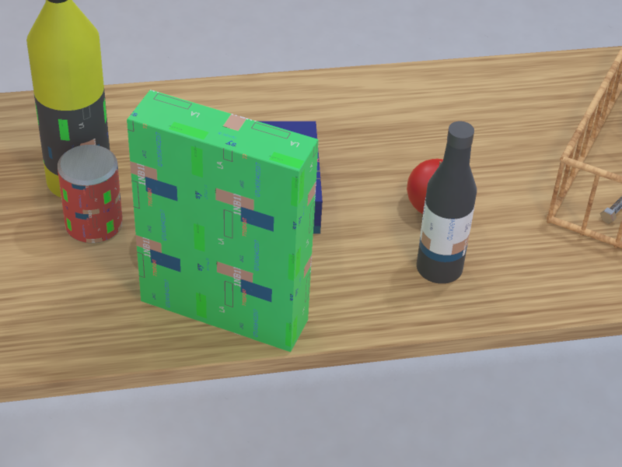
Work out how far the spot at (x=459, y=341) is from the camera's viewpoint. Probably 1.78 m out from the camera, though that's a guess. about 1.61 m
